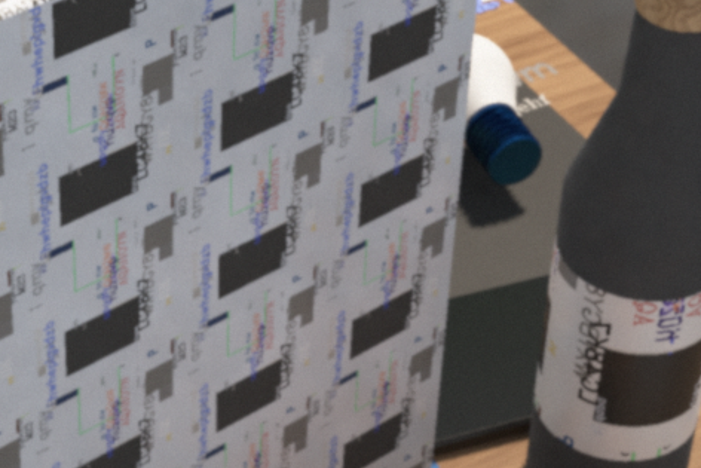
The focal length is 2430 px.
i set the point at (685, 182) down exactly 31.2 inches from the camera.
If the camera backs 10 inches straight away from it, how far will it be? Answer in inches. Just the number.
41.2

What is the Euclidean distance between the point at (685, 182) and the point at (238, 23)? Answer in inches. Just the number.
7.2

